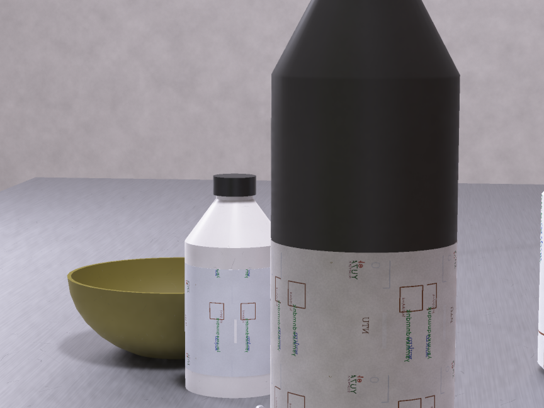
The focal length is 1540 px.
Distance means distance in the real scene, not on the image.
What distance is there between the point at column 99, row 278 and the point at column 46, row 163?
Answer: The vector from the point at column 99, row 278 to the point at column 46, row 163 has a length of 261.3 cm.
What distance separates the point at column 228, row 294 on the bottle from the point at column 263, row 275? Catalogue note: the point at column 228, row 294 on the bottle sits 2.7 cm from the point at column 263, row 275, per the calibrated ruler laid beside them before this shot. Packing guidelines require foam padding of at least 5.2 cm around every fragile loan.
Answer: Taking depth into account, the point at column 228, row 294 on the bottle and the point at column 263, row 275 are 2.7 cm apart.
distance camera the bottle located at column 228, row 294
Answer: The distance between the lens and the bottle located at column 228, row 294 is 104.1 cm.
